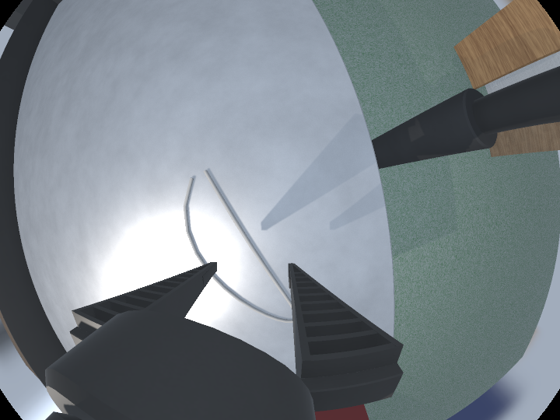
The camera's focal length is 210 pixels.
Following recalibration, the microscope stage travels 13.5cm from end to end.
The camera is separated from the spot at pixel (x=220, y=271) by 21.4cm.
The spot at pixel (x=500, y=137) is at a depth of 84.7cm.
